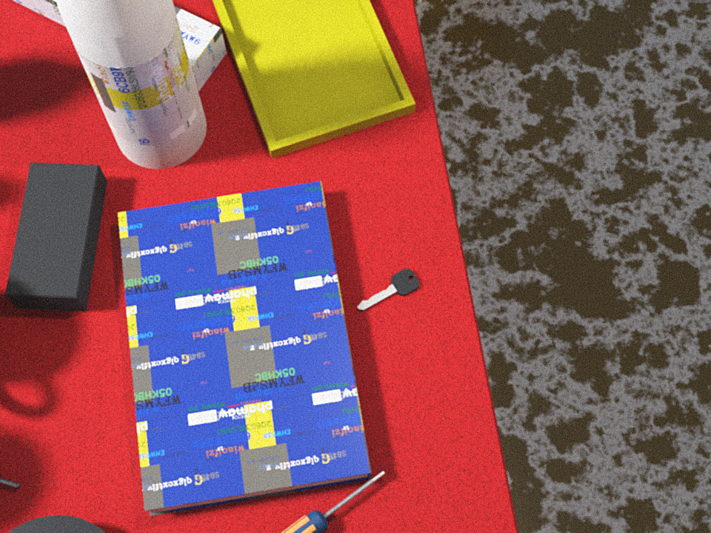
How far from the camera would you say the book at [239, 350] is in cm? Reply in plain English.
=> The book at [239, 350] has a depth from the camera of 84.4 centimetres.
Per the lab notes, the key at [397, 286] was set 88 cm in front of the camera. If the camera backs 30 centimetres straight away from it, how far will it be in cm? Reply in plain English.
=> That would be 118 centimetres.
